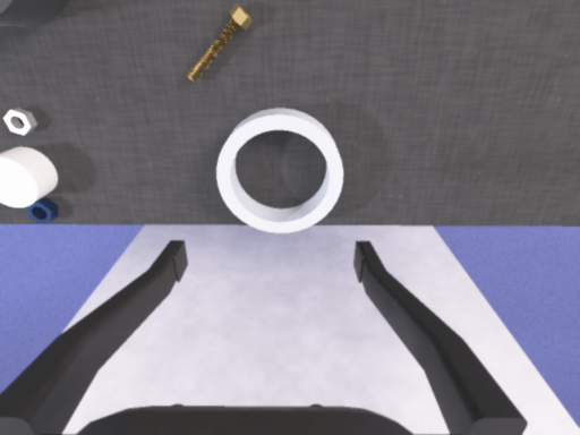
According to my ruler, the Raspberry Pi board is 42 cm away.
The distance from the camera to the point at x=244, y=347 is 55.2 cm.
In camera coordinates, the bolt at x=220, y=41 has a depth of 22 cm.
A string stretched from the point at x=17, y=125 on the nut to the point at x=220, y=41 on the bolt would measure 17.3 cm.
